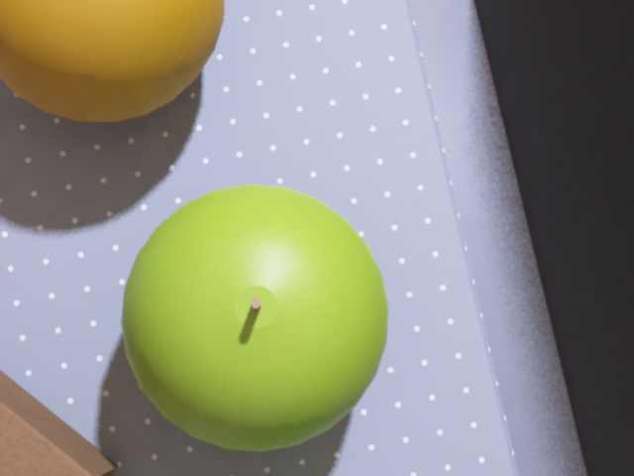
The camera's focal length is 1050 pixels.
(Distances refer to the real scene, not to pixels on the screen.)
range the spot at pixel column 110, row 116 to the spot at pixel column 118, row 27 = 32 mm
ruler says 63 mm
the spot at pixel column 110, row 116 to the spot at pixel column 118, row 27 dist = 63 mm
